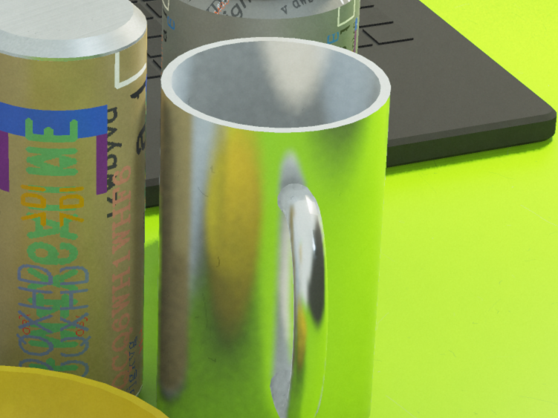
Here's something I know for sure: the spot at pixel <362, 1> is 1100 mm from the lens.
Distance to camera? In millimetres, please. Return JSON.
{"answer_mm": 1100}
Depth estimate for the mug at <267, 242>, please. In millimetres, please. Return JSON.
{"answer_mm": 751}
